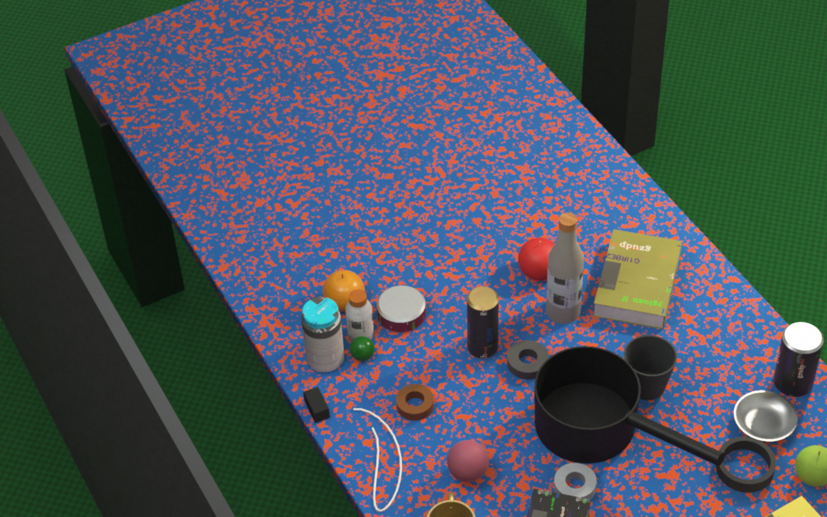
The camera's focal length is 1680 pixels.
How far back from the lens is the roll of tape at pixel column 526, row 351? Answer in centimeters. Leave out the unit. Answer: 286
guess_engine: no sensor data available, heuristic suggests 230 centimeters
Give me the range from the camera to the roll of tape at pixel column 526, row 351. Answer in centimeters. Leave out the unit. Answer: 286
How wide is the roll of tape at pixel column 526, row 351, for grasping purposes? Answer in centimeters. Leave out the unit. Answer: 6
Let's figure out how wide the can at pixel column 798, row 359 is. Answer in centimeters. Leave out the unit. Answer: 6
